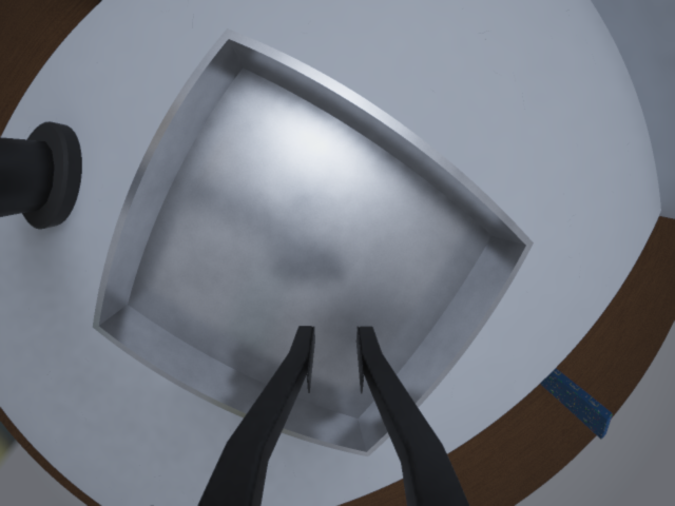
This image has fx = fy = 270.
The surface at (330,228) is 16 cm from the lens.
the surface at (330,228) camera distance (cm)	16
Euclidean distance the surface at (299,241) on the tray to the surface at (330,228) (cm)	2
